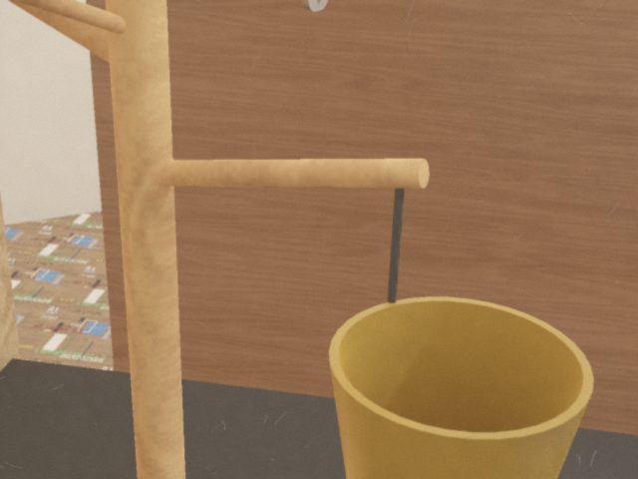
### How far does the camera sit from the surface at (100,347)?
Depth: 2448mm.

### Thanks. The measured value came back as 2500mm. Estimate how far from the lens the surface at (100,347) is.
Depth: 2500mm.

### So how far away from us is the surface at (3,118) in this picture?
3101mm from the camera.

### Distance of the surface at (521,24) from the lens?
It's 720mm away.

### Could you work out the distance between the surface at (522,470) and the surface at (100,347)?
I get 2347mm.

